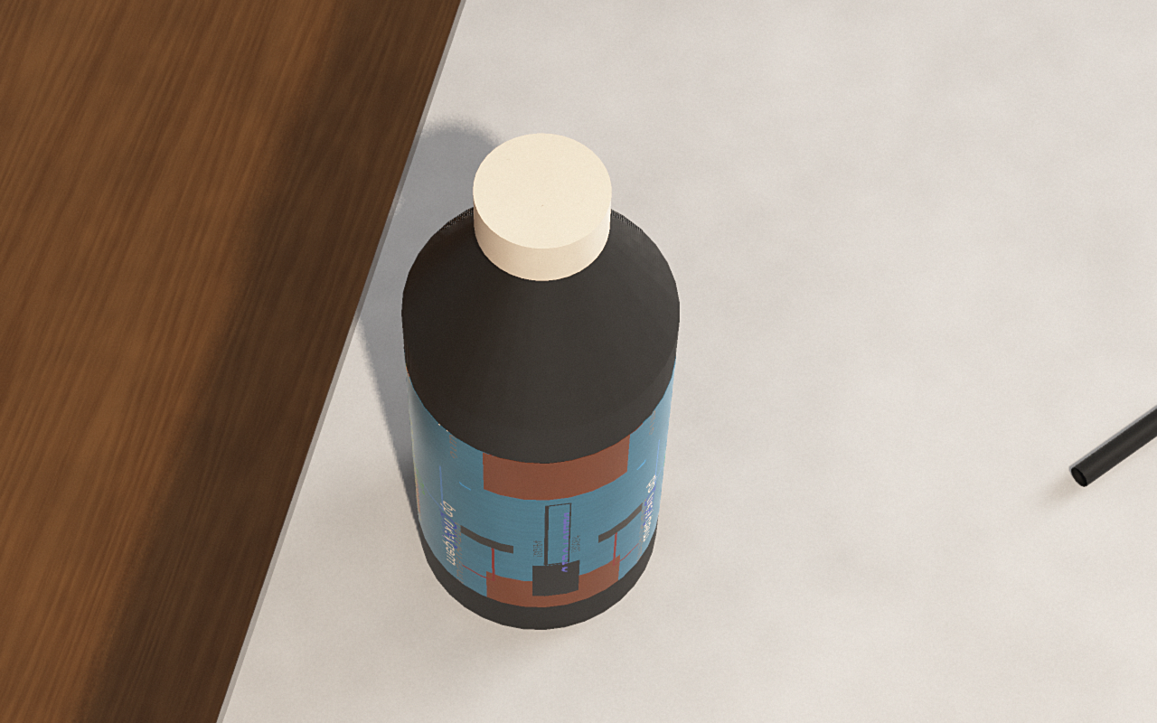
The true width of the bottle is 62 mm.
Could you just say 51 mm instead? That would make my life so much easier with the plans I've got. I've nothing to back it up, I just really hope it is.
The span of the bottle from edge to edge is 62 mm.
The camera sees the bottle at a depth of 550 mm.
